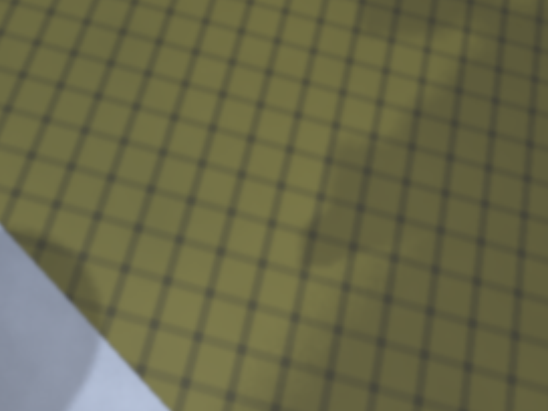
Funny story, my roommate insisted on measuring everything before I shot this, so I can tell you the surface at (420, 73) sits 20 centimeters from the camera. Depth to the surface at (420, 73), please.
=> That's 20 centimeters.
